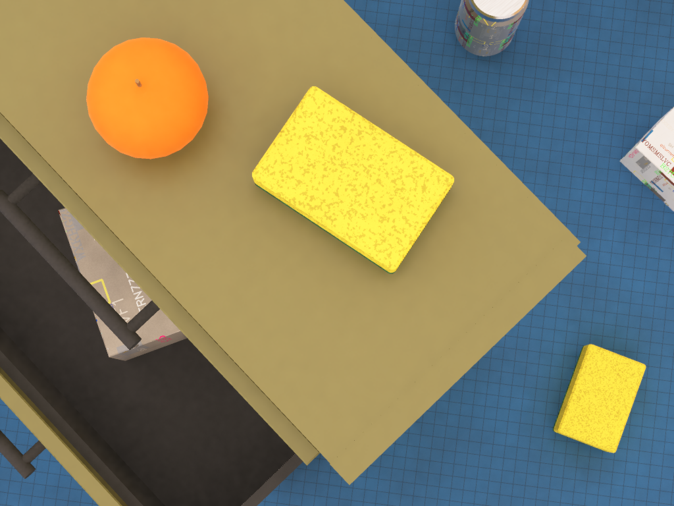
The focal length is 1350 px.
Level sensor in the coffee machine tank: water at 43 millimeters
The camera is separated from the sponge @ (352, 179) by 808 millimeters.
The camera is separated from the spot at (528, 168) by 1476 millimeters.
